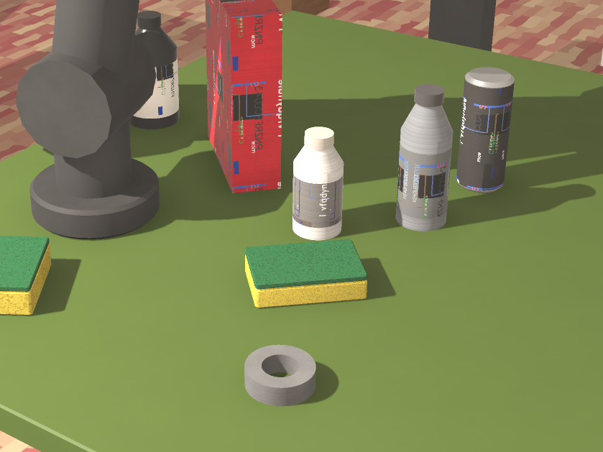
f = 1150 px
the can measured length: 14 cm
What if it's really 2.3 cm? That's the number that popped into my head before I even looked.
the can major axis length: 14 cm
